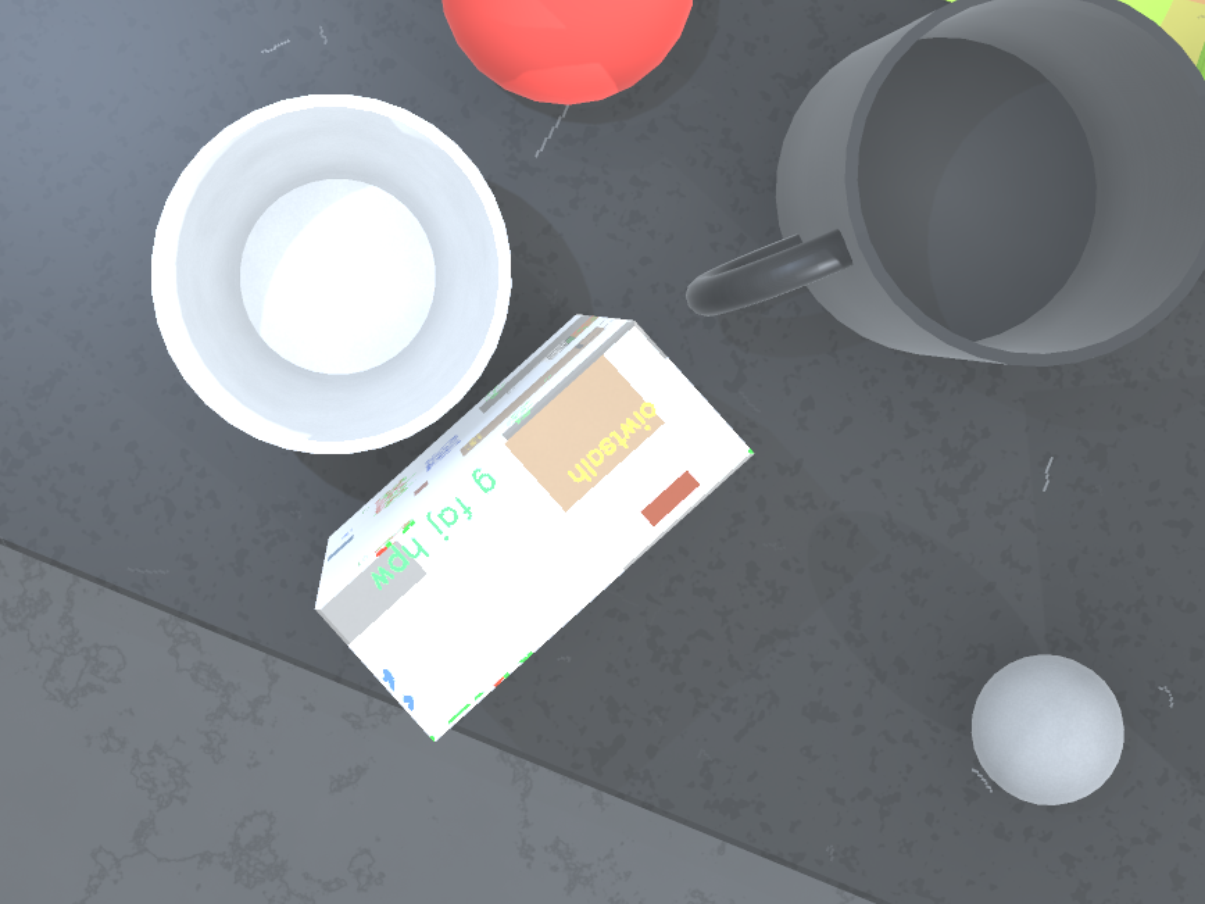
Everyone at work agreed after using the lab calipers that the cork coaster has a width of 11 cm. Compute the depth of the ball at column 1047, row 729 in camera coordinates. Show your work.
Physical span ≈ 3.9 cm
Edge pixels: (972, 729), (1123, 729)
Span in pixels = 1123 − 972 = 151 px
Focal length ≈ 2790 px
Depth = focal length × physical span ÷ span in pixels = 2790 × 3.9 ÷ 151 = 72.1 cm
